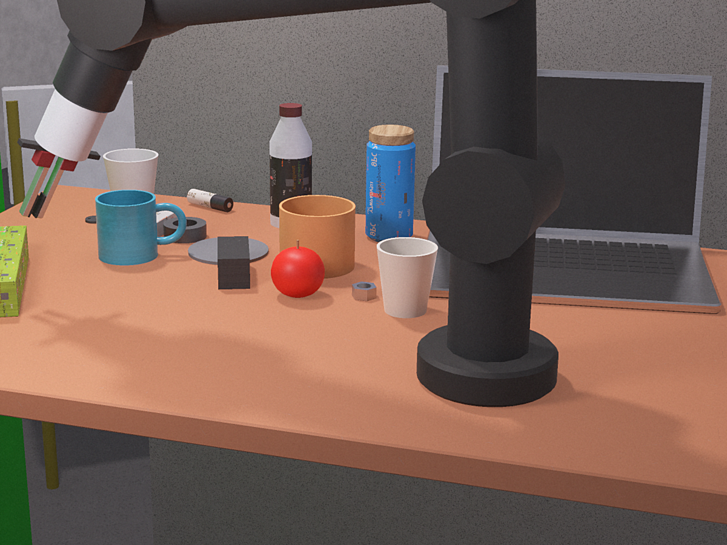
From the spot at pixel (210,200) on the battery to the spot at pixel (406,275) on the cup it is 0.48 meters.
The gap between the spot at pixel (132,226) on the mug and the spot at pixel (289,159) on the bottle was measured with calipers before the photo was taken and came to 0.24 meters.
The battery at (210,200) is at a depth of 1.77 meters.
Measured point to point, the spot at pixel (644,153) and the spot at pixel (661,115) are 0.05 meters apart.
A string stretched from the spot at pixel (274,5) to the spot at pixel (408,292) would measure 0.35 meters.
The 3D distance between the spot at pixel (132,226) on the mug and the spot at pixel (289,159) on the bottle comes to 0.24 meters.
